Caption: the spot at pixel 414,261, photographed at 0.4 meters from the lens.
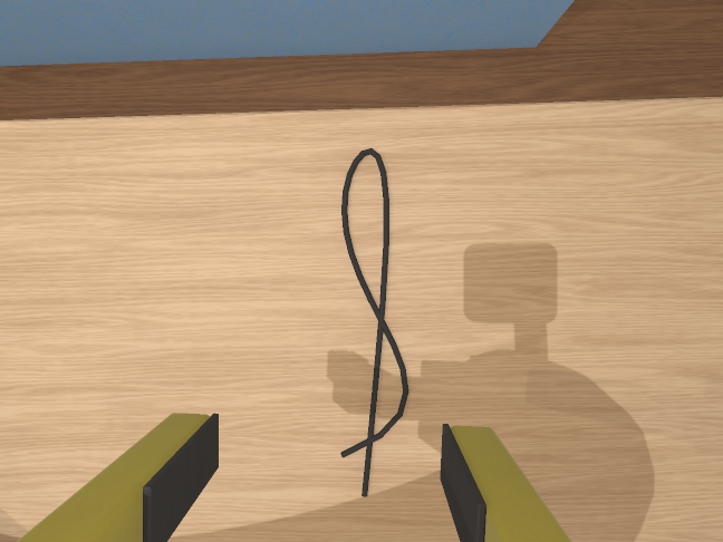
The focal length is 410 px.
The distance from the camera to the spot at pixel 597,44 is 1.284 meters.
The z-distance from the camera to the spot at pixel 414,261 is 0.4 meters.
